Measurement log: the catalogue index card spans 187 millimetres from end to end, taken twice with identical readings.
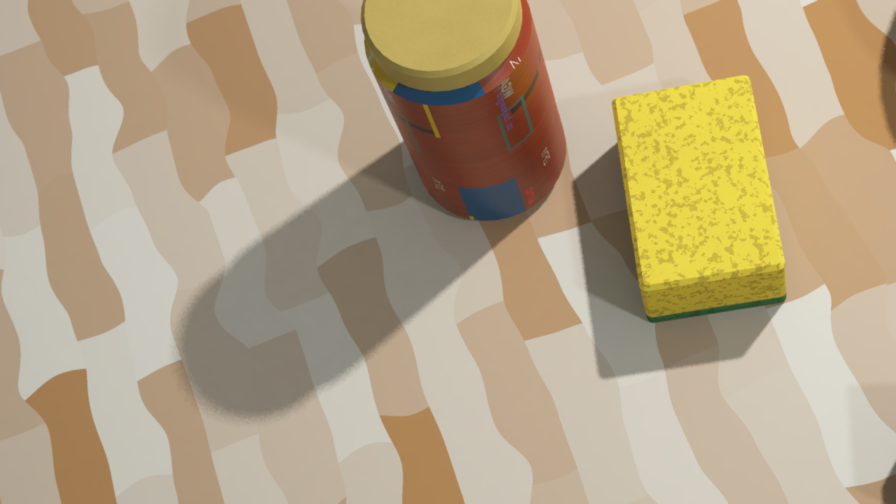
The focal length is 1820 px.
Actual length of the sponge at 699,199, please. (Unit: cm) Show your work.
Distance from the camera ≈ 79.8 cm
Opposite edges: (680, 86), (718, 312)
Span in pixels = √((718 - 680)² + (312 - 86)²) = 229 px
True span = distance from the camera × span in pixels / focal length = 79.8 × 229 / 1820 = 10.0 cm
